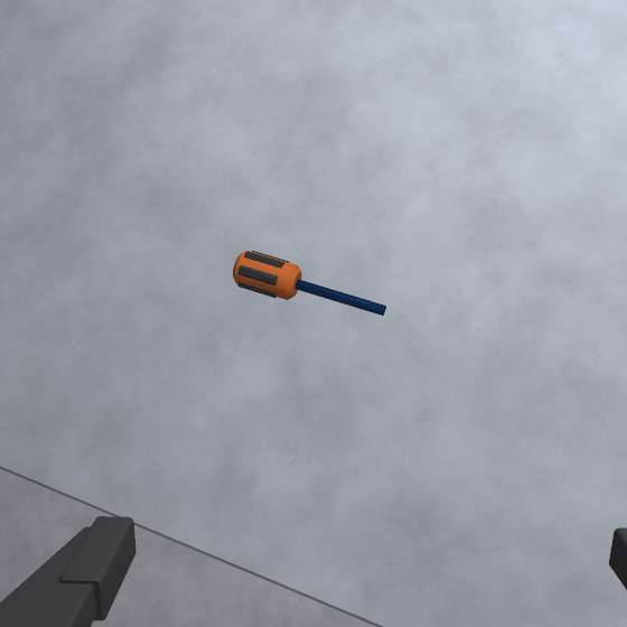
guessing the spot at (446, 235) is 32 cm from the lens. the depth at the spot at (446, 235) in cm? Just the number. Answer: 38.8
